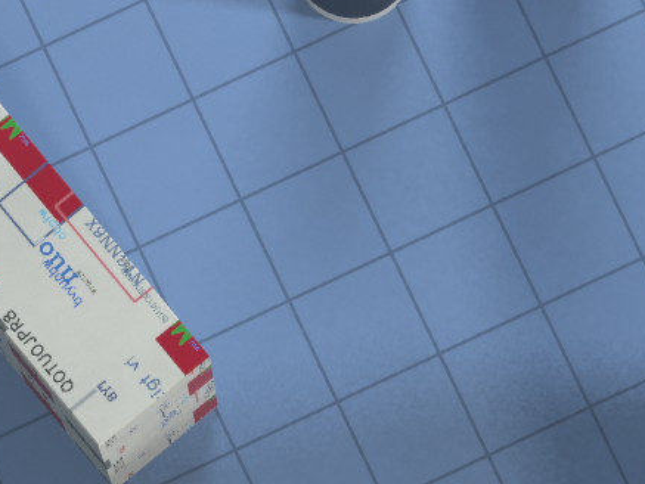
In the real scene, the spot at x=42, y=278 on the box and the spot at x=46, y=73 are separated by 0.23m, point to point.
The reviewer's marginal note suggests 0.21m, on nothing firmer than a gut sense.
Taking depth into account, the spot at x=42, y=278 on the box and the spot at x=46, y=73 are 0.23m apart.
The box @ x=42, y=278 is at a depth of 2.74m.
